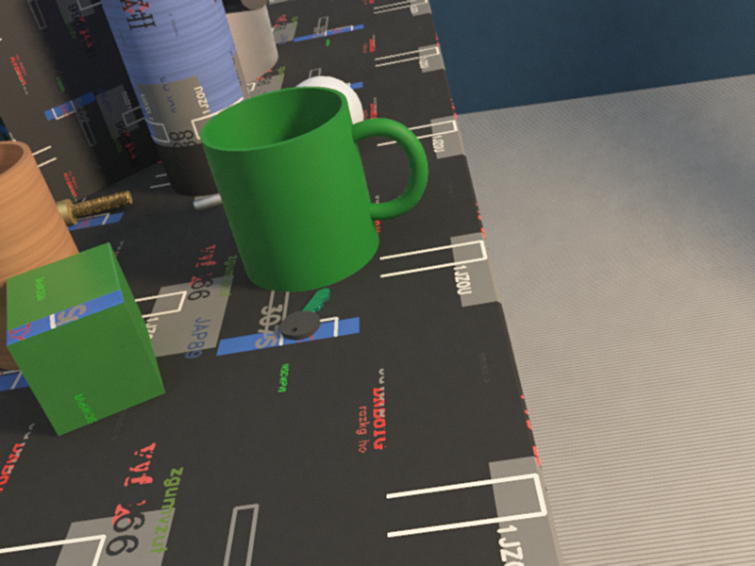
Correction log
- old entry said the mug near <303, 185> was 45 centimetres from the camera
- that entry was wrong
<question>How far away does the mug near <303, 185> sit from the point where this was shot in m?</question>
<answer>0.414 meters</answer>
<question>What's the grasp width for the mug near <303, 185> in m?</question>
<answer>0.112 meters</answer>
